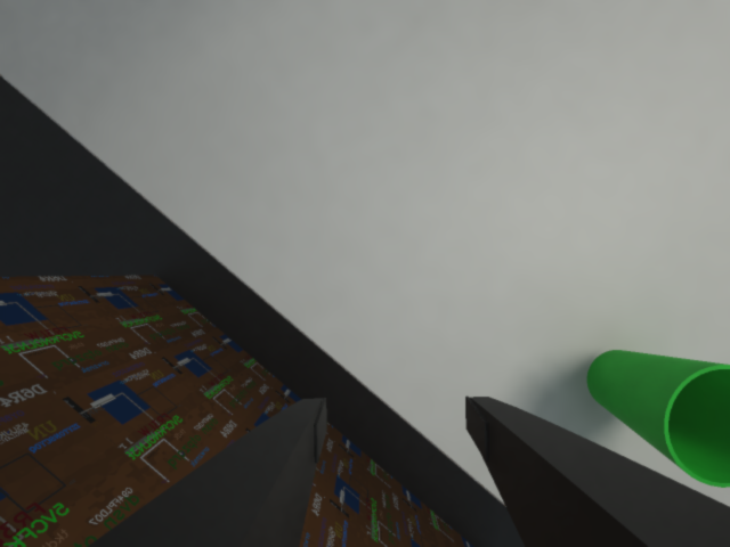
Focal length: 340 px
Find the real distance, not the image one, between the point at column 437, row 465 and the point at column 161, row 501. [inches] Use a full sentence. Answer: A straight line from the point at column 437, row 465 to the point at column 161, row 501 would be 45.5 inches long.
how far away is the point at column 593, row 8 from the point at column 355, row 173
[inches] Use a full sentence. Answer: The direct distance between the point at column 355, row 173 and the point at column 593, row 8 works out to 11.5 inches.
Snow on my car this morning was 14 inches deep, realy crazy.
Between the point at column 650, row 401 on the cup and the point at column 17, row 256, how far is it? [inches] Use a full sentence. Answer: Taking depth into account, the point at column 650, row 401 on the cup and the point at column 17, row 256 are 60 inches apart.
